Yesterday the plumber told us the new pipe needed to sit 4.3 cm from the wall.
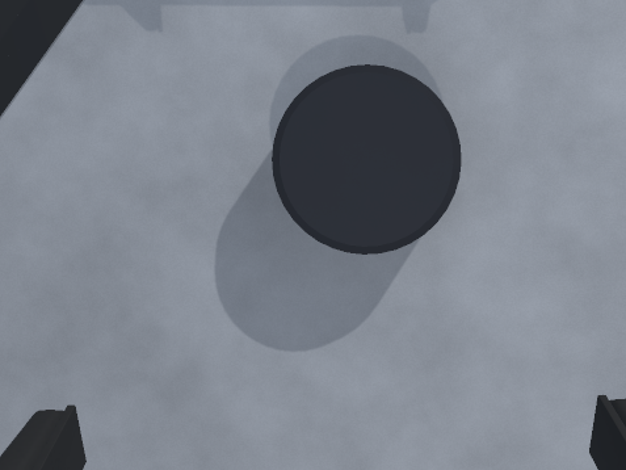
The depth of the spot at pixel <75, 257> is 35.3 cm.
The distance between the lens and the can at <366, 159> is 29.9 cm.
